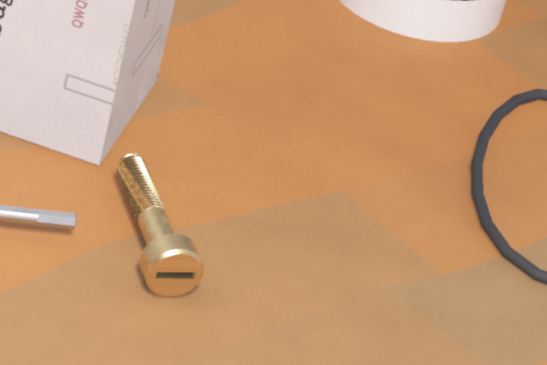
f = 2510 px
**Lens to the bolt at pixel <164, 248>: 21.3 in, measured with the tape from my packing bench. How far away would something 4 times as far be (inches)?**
85.2 in.

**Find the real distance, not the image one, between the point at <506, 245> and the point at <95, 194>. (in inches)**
3.8 in.

